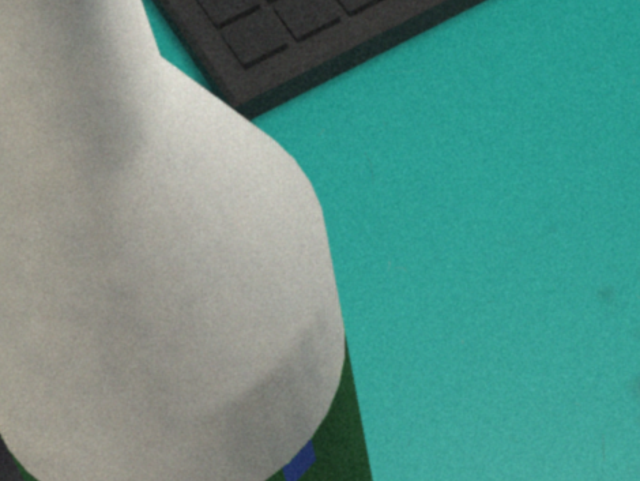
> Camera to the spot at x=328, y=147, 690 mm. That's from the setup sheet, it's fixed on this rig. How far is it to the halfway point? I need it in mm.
345 mm
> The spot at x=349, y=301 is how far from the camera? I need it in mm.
655 mm
